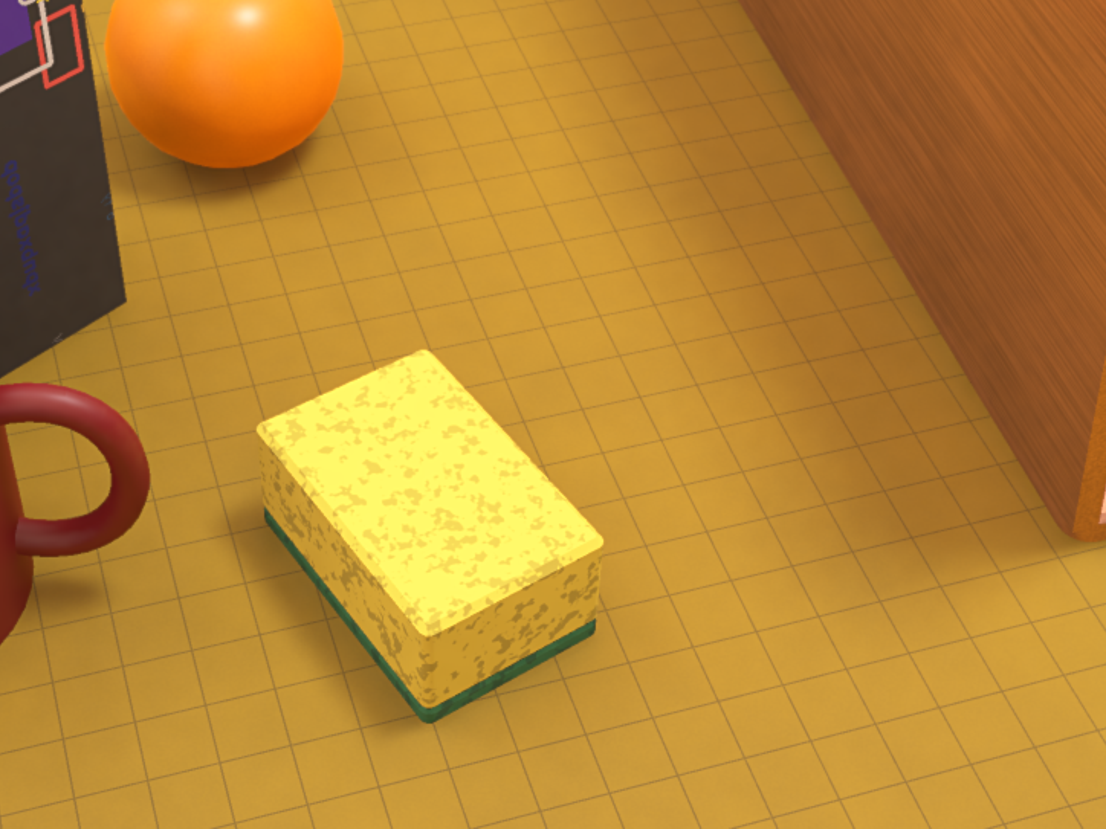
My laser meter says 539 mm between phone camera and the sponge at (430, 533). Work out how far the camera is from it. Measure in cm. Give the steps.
Depth ≈ 53.9 cm (given)
So the depth is 53.9 cm.
